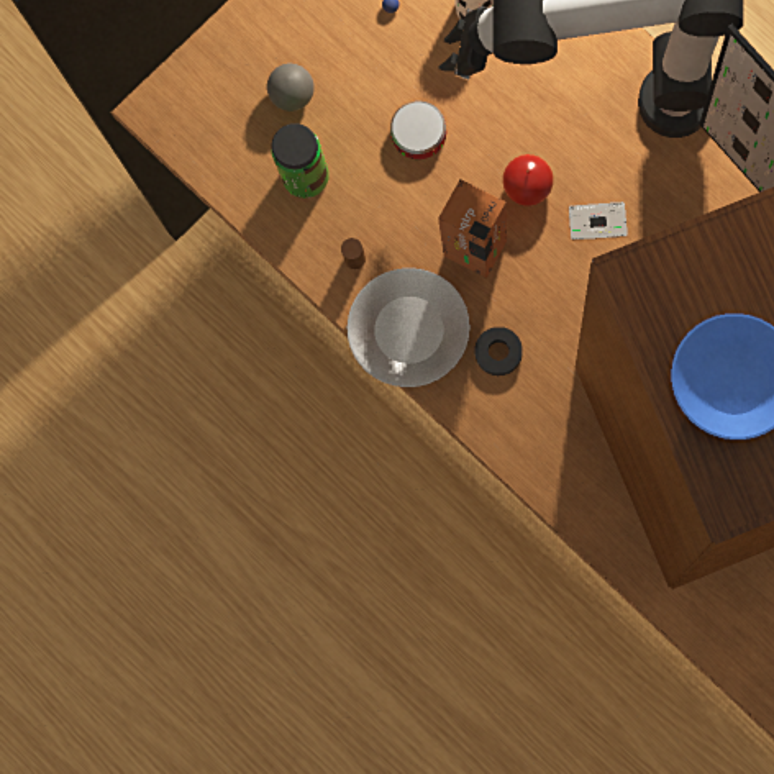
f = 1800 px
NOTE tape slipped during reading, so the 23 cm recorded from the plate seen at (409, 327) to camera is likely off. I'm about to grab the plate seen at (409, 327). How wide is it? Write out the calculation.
Distance ≈ 270.1 cm
Edge pixels: (348, 327), (468, 327)
Apparent size = 468 - 348 = 120 px
Real size = distance · apparent size / focal length = 270.1 · 120 / 1800 = 18.0 cm
